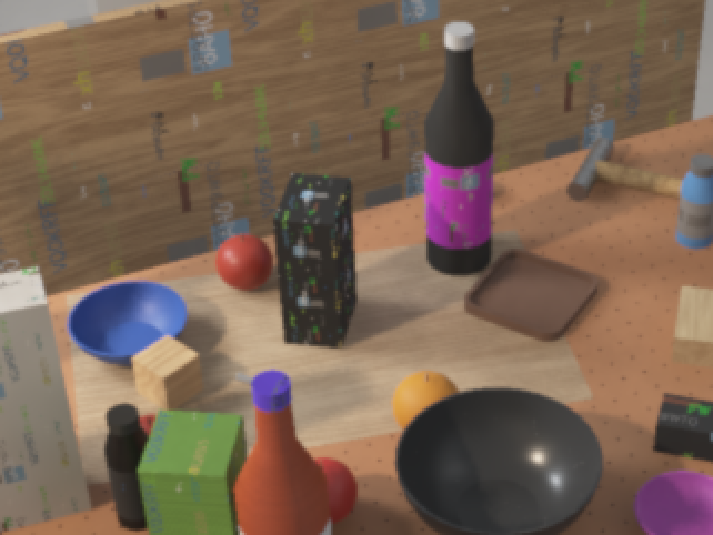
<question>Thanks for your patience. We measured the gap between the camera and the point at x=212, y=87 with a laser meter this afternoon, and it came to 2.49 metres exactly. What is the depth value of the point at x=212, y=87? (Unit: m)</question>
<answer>2.49 metres</answer>
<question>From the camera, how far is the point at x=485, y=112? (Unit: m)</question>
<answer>2.04 metres</answer>
